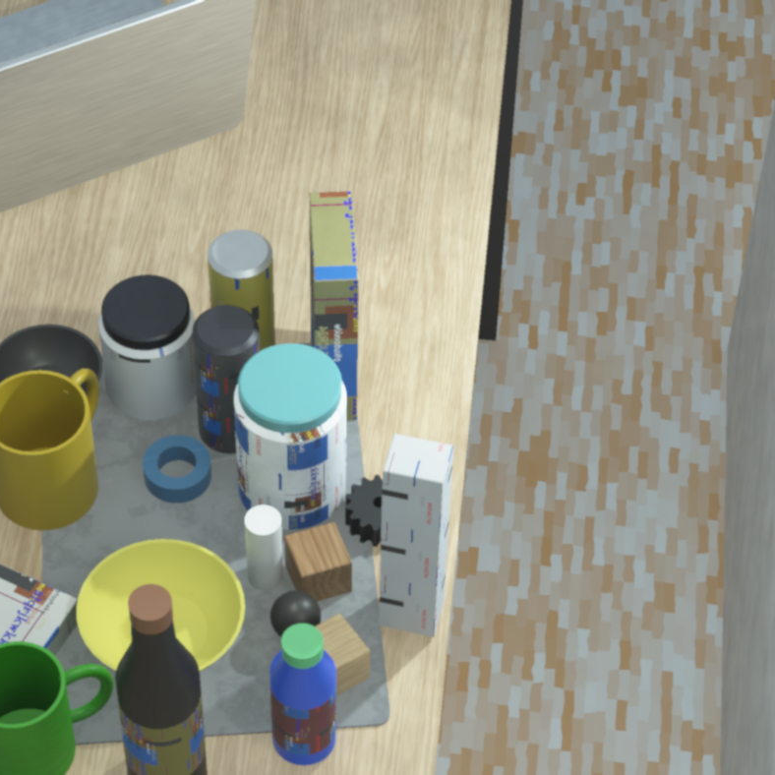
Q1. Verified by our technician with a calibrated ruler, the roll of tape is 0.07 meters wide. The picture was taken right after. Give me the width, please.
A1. 0.07 meters

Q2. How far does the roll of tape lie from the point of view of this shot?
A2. 2.55 meters

